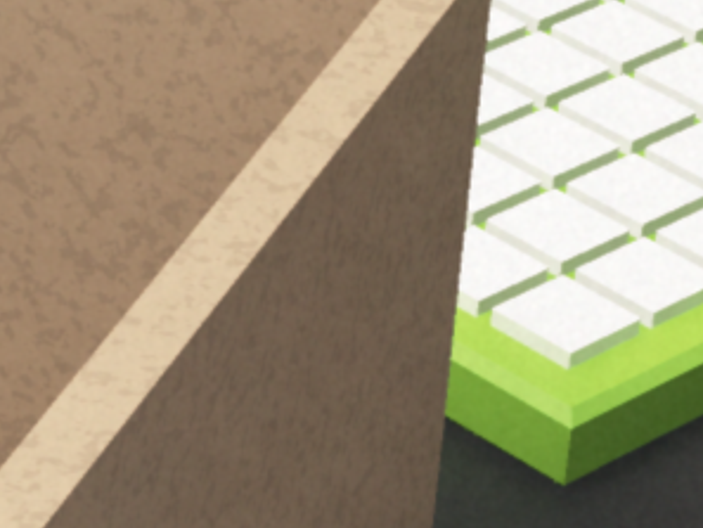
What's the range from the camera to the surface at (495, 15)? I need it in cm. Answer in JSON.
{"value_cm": 79.5}
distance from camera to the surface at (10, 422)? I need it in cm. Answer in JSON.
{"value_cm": 63.8}
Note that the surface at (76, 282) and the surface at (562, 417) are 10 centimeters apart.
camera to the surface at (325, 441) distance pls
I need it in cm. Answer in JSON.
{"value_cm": 56.3}
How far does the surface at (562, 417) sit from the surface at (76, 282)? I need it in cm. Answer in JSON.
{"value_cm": 10}
